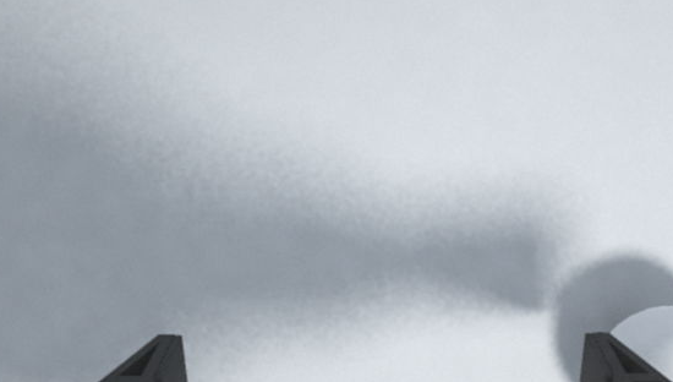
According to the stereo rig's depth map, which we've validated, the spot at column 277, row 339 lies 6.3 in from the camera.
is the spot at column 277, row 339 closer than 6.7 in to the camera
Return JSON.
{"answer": true}
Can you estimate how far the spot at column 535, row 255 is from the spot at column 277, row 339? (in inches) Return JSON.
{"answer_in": 2.6}
